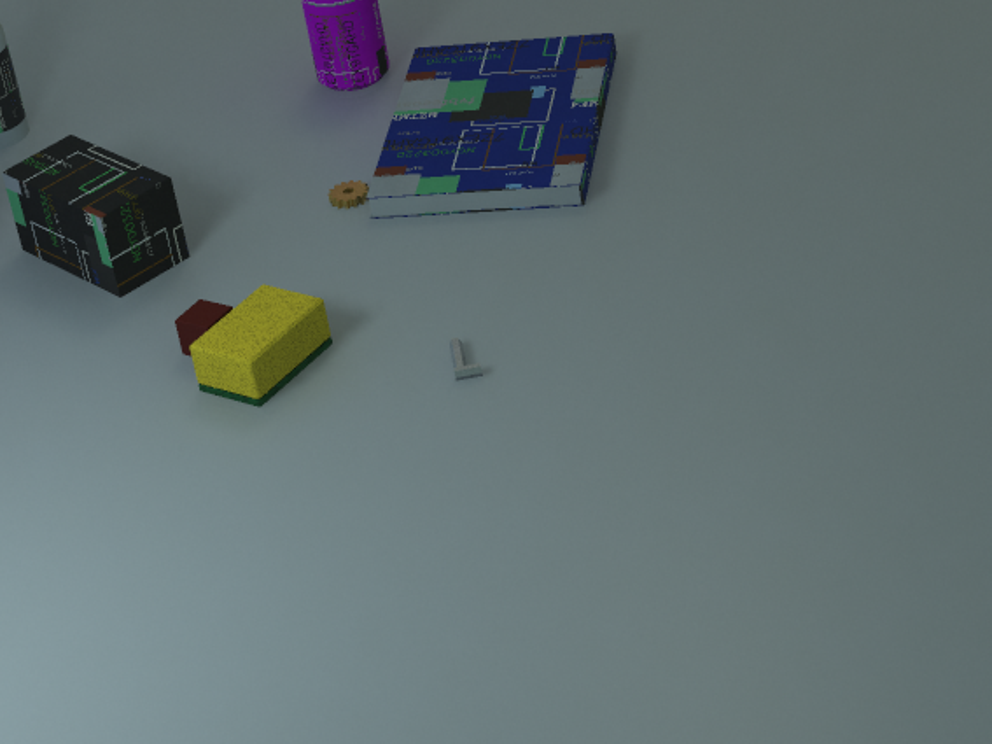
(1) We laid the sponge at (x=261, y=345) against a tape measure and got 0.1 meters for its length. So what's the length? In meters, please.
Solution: 0.1 meters
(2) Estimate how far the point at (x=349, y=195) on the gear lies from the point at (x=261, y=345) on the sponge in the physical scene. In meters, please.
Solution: 0.25 meters
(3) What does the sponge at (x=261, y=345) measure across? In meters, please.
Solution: 0.07 meters
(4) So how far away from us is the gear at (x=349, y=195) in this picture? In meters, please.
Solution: 2.23 meters
